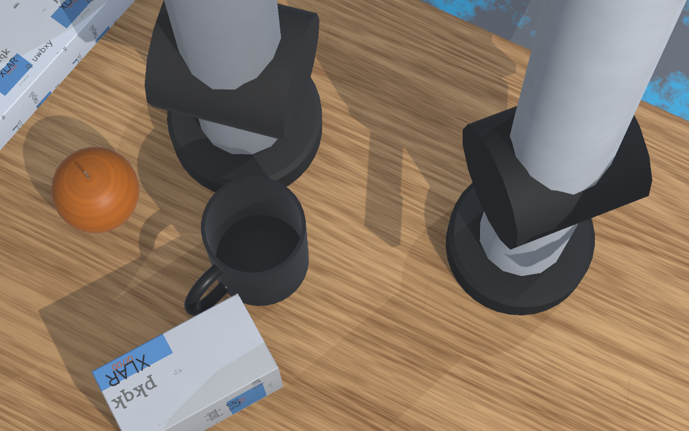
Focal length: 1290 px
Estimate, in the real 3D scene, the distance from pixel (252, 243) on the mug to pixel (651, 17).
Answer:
roughly 49.6 cm
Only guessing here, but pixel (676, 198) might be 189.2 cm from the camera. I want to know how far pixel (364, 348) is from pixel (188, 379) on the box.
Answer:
roughly 15.3 cm
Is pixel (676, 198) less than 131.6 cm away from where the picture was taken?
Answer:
yes
